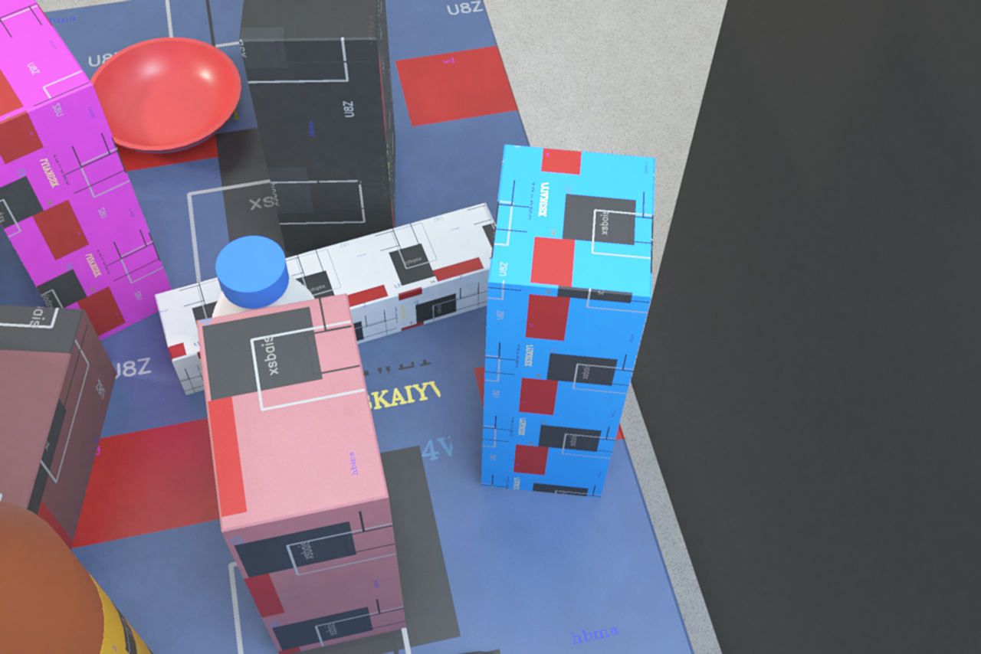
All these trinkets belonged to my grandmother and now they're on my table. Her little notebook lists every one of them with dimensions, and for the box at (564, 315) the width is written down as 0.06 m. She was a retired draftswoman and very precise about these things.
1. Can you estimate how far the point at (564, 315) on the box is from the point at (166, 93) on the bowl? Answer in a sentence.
It comes to 0.383 m.
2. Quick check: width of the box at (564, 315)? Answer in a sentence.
You said it's 0.06 m.
